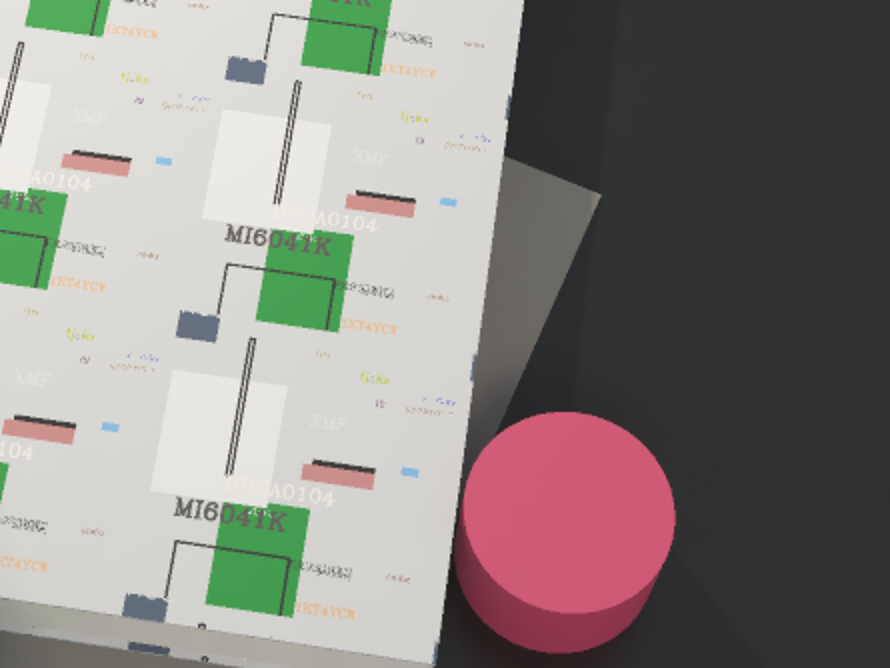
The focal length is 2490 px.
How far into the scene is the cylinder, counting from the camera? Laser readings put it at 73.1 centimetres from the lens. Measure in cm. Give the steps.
Depth ≈ 73.1 cm, as given
There's nothing to calculate: the depth is 73.1 cm.
